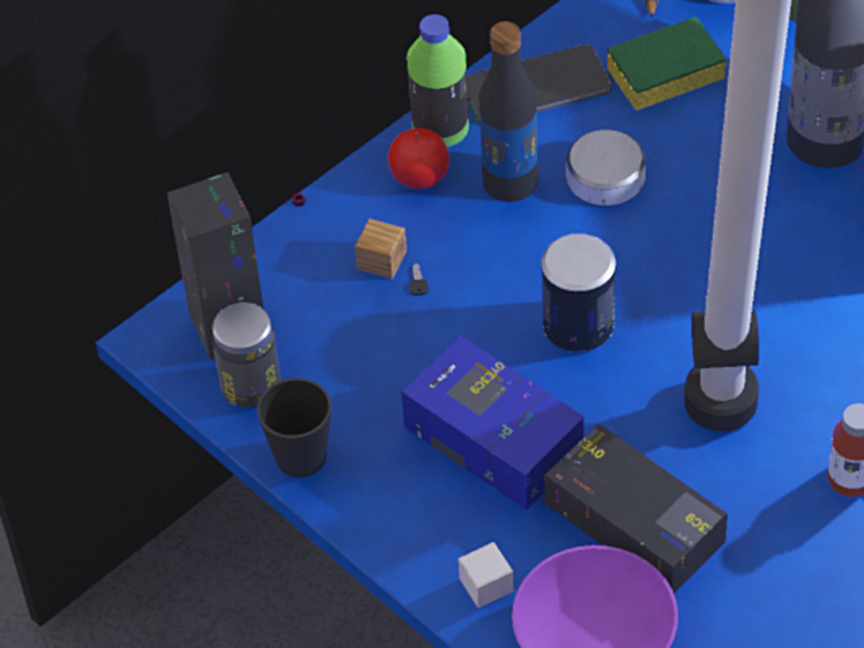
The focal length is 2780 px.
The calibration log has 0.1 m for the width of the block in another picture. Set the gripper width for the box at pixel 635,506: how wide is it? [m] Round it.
0.1
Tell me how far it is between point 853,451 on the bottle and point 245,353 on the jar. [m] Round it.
0.6
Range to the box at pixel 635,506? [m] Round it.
2.7
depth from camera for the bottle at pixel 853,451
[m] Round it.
2.7
